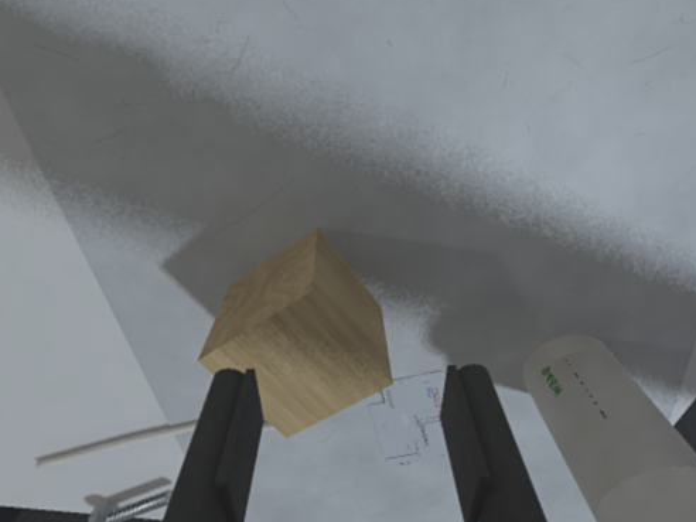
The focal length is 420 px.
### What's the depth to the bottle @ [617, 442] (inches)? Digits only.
7.7

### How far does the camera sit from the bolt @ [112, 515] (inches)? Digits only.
12.5

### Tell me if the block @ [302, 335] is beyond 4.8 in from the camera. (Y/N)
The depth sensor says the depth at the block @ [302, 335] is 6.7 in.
Y.

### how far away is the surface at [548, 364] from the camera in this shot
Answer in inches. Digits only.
9.5

